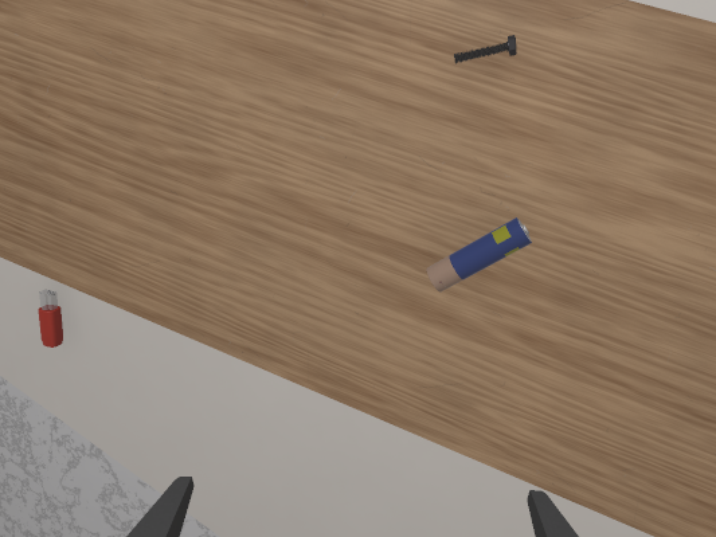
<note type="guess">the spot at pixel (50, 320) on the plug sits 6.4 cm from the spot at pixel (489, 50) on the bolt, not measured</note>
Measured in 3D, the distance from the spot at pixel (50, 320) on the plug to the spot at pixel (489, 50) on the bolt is 40.2 cm.
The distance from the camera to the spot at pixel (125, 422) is 46 cm.
